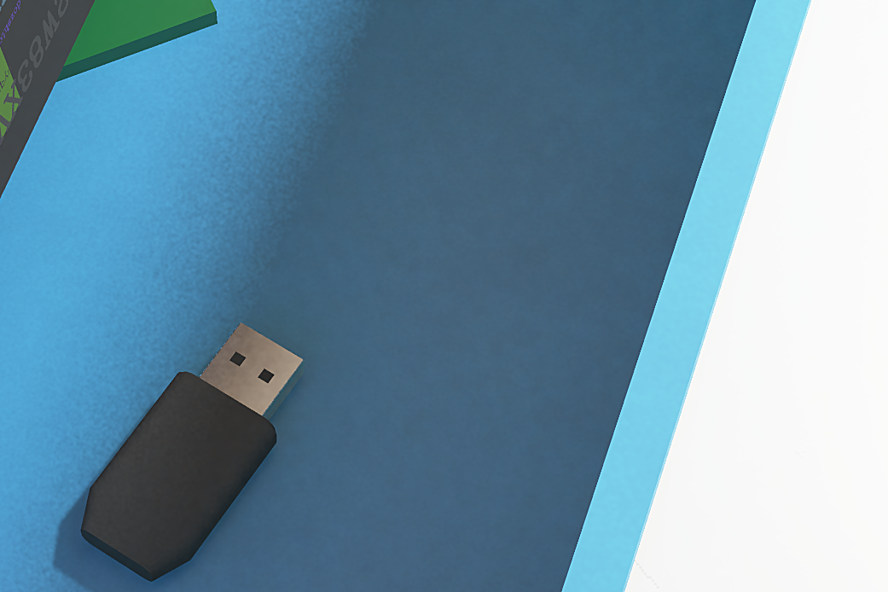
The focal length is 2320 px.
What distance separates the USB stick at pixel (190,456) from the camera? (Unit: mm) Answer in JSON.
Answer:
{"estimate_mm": 348}
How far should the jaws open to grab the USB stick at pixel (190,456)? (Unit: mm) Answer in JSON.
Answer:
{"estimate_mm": 18}
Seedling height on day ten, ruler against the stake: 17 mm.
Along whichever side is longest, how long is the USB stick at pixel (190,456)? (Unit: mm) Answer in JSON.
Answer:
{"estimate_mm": 42}
